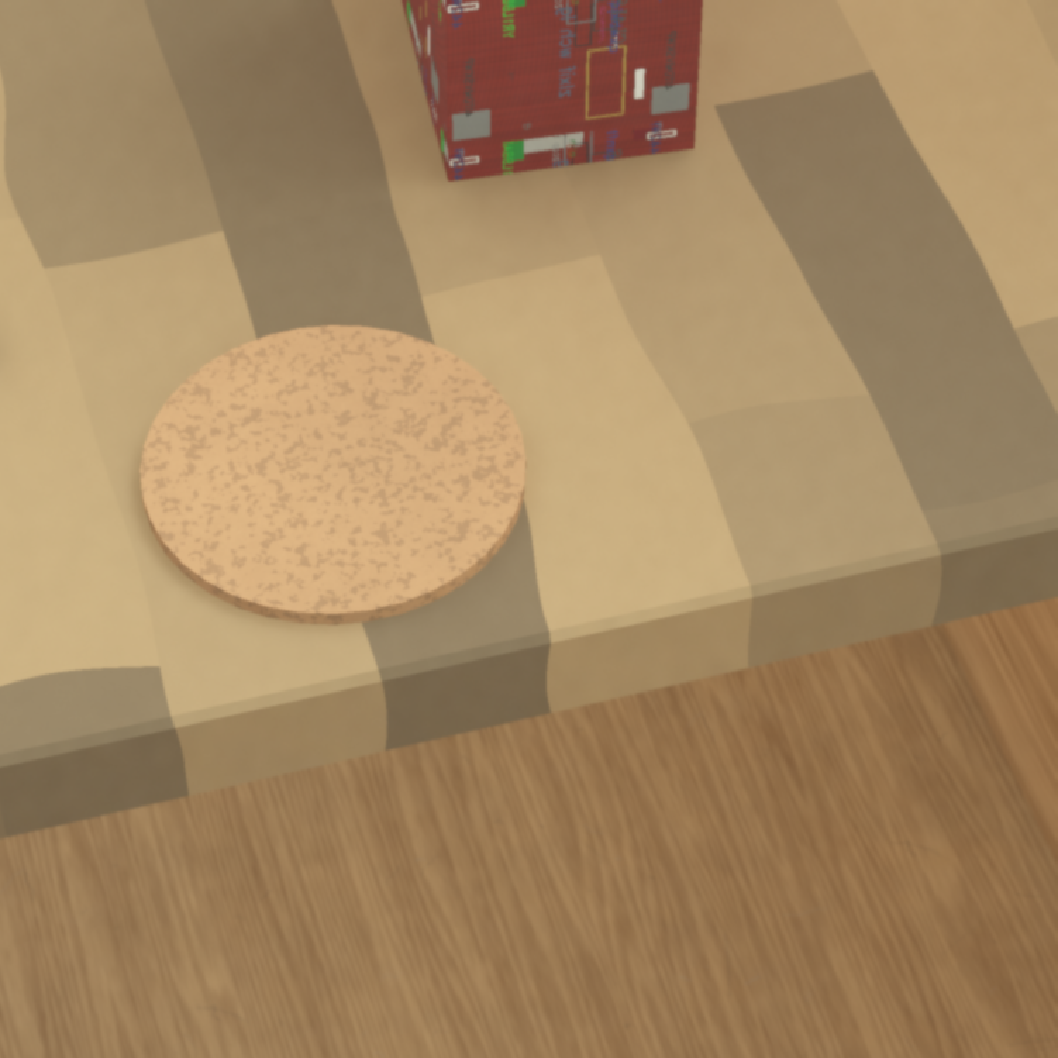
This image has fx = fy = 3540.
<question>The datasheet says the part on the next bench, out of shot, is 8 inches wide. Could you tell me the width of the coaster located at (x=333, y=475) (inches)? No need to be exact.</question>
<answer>roughly 4 inches</answer>
